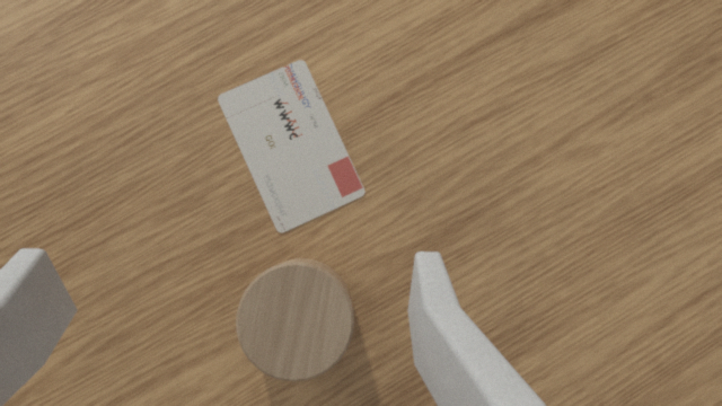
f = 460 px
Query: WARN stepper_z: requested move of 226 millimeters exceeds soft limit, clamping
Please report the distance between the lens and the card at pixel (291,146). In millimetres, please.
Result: 261
